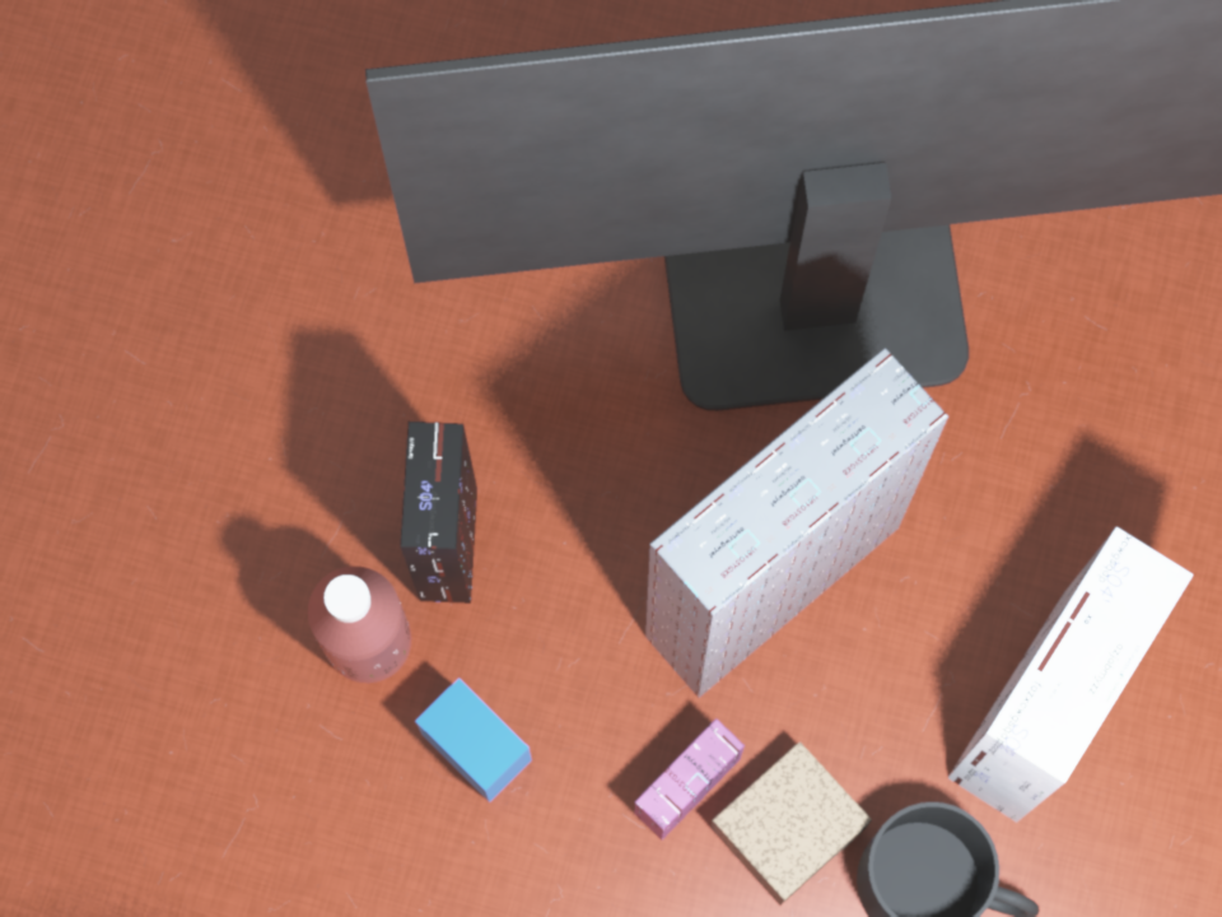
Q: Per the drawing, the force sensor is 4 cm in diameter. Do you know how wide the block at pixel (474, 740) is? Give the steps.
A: Distance from the camera ~ 186.4 cm
Endpoints: (450, 763), (496, 717)
Span in the image = sqrt((496 - 450)**2 + (763 - 717)**2) = 65 px
Focal length ~ 2640 px
True span = distance from the camera * span in the image / focal length = 186.4 * 65 / 2640 = 4.6 cm
